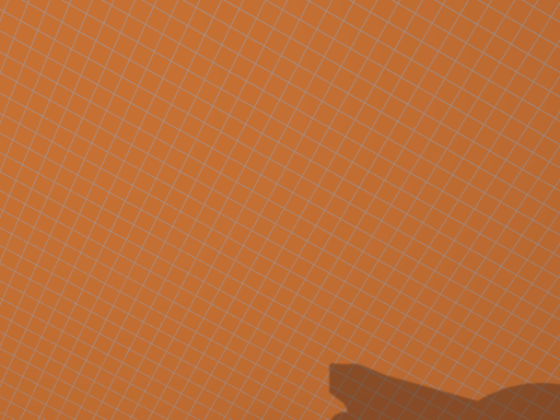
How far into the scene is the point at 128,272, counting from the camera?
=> roughly 0.271 m
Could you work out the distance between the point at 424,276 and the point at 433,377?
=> roughly 0.05 m
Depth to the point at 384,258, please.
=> roughly 0.261 m
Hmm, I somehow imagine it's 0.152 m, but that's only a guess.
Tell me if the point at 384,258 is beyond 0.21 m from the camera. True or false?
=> true
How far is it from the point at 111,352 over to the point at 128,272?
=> roughly 0.042 m
